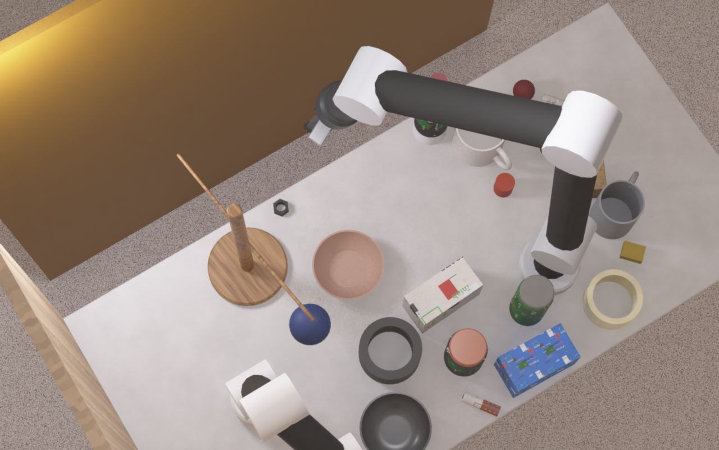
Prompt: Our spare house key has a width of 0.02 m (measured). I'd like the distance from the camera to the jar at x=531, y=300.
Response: 2.33 m

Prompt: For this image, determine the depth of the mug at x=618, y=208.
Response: 2.51 m

